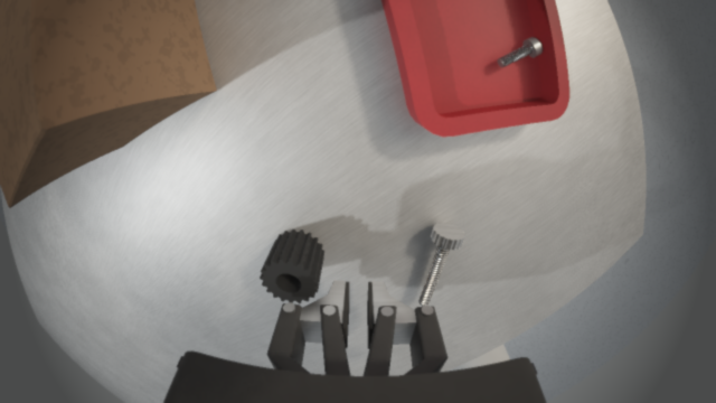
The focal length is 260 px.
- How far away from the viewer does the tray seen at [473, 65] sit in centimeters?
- approximately 7.9 centimetres
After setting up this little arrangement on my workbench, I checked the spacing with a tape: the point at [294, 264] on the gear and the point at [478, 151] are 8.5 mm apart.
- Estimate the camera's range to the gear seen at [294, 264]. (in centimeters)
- approximately 9.3 centimetres
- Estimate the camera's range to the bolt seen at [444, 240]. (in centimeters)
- approximately 9.9 centimetres
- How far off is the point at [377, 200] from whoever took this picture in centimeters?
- approximately 10.6 centimetres
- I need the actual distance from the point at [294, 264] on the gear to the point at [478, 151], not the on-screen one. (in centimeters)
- Roughly 8.5 centimetres. The 8.5 mm figure must have the wrong number or unit.
